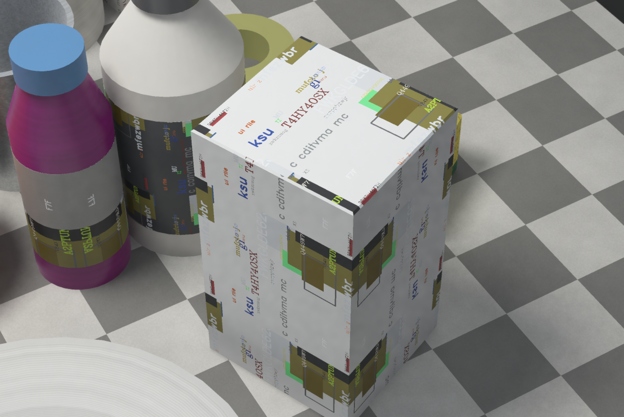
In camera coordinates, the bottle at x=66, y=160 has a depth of 568 millimetres.
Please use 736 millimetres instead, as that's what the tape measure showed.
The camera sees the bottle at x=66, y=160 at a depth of 736 millimetres.
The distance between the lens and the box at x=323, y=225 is 639 millimetres.
